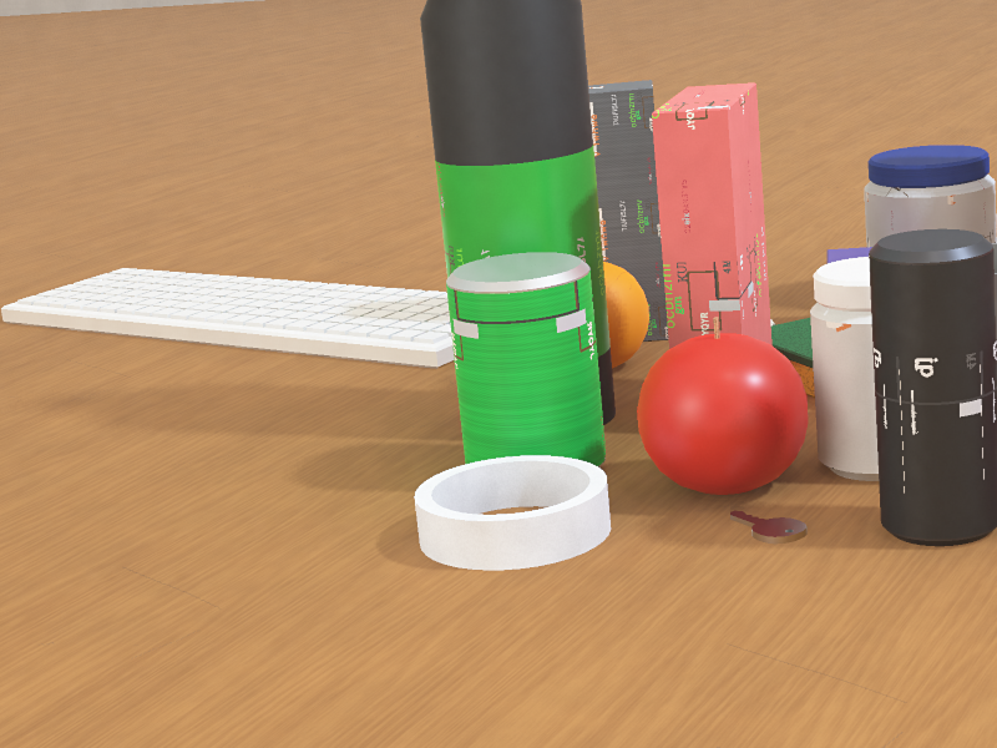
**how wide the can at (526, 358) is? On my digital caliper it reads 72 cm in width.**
That 72 cm doesn't fit this picture. I'd estimate 72 mm.

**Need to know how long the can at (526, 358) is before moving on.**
It comes to about 108 mm.

